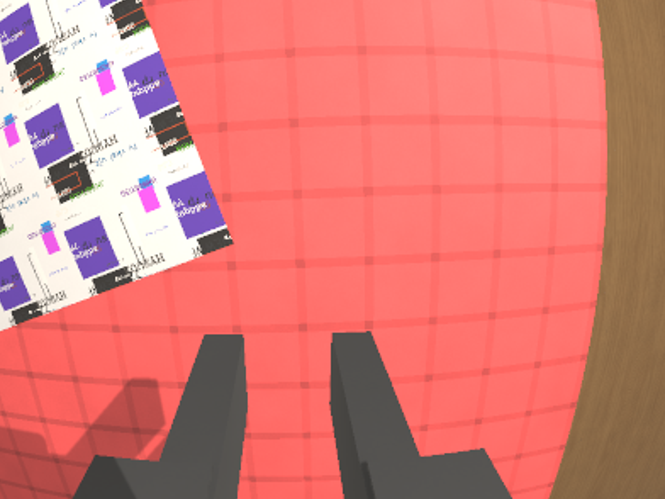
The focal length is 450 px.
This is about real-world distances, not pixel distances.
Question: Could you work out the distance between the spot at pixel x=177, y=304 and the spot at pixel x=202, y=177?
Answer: 5.4 centimeters.

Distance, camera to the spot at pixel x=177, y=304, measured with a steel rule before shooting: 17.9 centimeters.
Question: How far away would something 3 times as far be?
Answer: 53.7 centimeters.

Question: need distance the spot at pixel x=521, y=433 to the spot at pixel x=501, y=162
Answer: 13.4 centimeters.

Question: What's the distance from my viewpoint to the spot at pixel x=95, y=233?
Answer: 17 centimeters.

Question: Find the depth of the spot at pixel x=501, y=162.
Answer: 17.4 centimeters.

